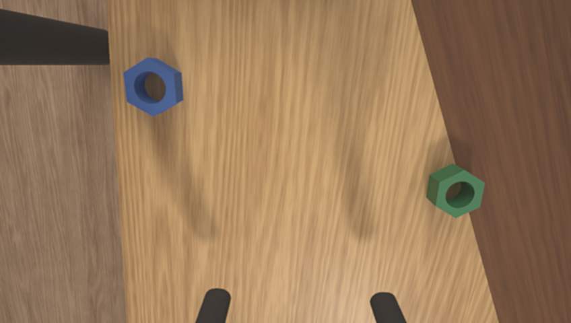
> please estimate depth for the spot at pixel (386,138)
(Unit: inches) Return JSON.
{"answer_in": 5.6}
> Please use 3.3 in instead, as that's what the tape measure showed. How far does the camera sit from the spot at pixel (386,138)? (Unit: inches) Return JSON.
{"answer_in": 3.3}
